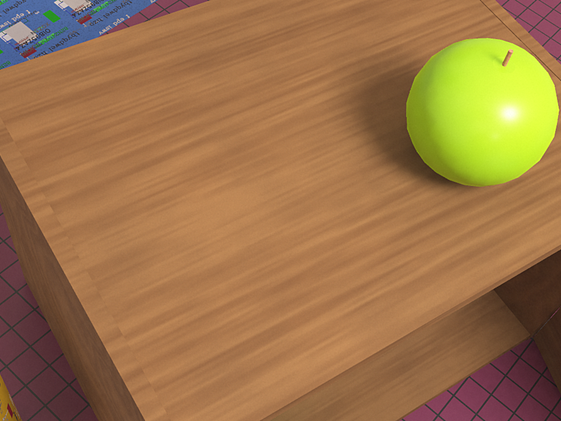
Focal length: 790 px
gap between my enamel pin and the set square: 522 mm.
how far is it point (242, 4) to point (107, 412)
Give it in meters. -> 0.277
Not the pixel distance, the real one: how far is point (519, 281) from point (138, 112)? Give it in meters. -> 0.351
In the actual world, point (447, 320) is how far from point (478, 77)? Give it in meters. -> 0.302
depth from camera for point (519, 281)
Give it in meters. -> 0.644
